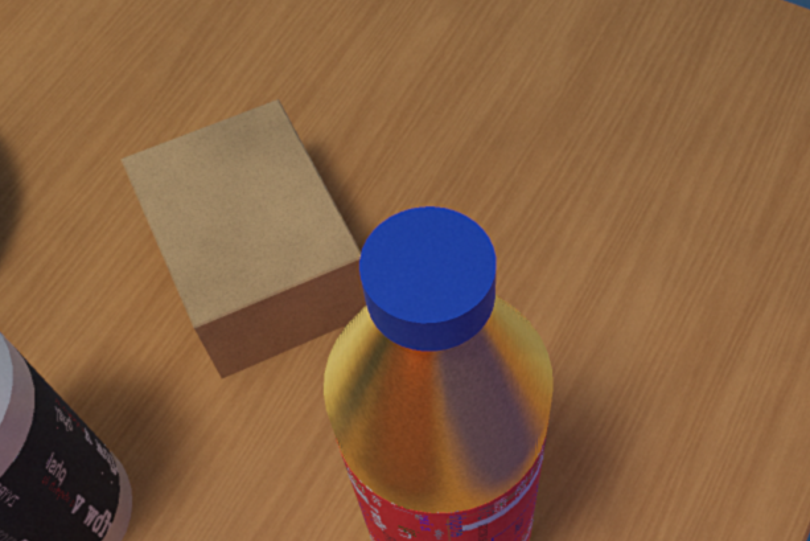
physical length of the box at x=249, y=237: 4 inches
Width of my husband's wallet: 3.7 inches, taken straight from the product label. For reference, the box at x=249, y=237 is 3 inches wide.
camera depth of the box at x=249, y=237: 17 inches
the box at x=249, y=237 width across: 3 inches
